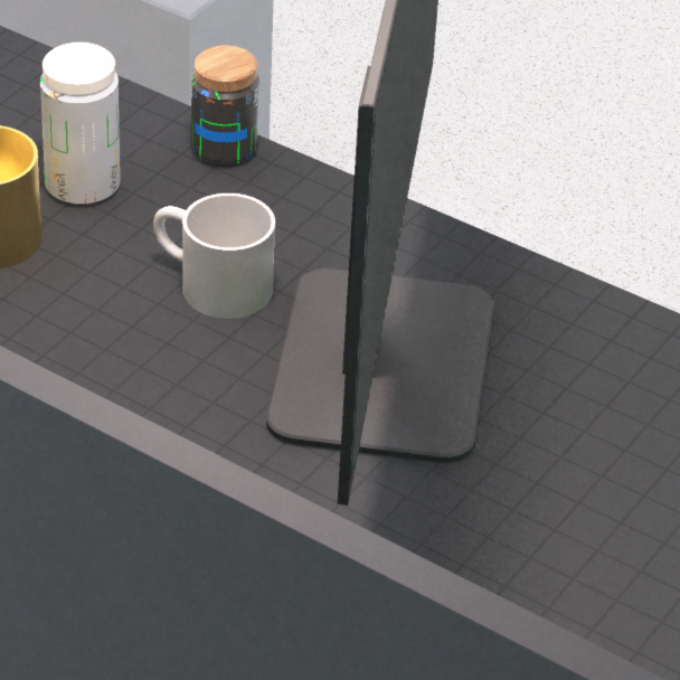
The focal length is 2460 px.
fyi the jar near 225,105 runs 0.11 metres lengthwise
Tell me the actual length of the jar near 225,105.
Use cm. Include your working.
Actual size = 11.0 cm (given)
There's nothing to calculate: the length is 11.0 cm.
